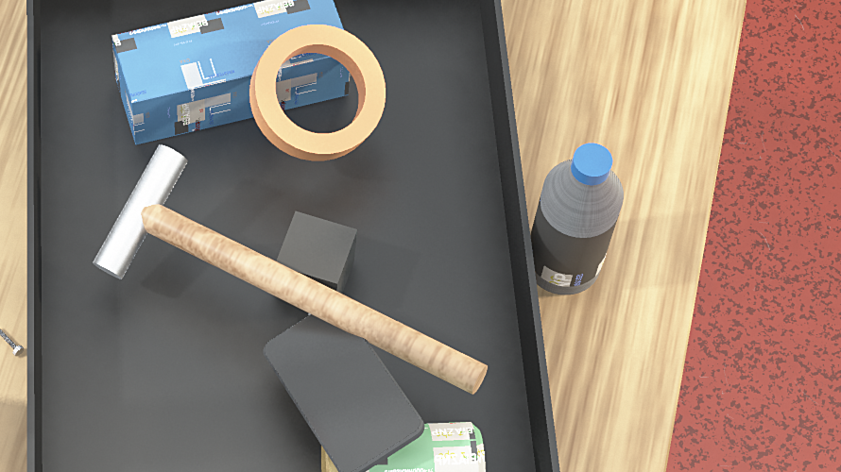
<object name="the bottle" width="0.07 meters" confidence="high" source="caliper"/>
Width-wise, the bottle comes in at 0.07 meters.
